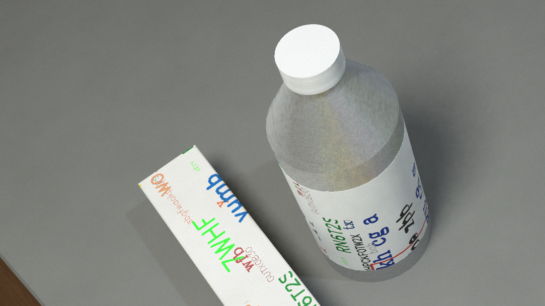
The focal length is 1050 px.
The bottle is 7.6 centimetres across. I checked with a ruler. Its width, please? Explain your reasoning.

Actual size ≈ 7.6 cm (given)
No estimate is needed, so the answer is 7.6 cm.
